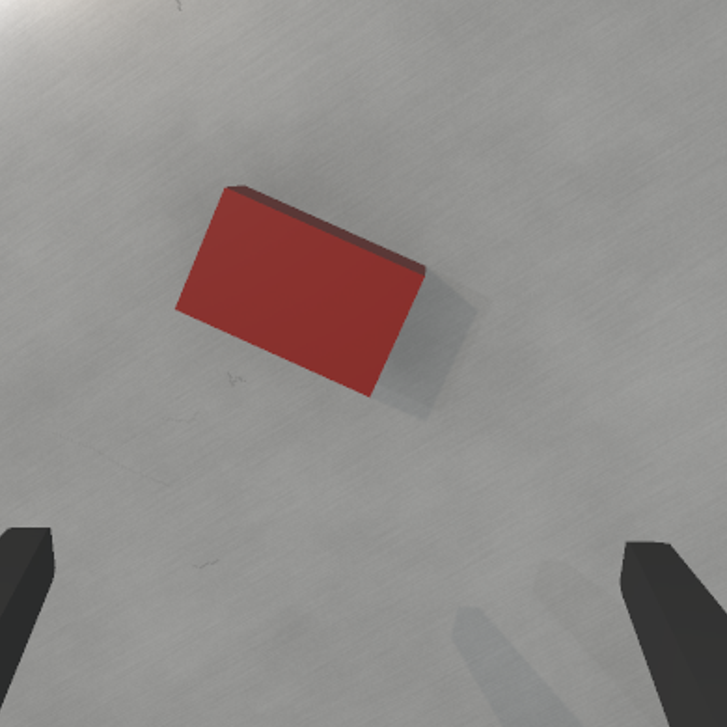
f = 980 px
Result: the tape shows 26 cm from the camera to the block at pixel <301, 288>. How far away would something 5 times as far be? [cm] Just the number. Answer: 130
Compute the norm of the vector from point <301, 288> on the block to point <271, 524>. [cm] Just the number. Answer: 8
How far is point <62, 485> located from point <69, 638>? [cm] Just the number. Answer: 5
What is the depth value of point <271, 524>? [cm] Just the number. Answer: 30
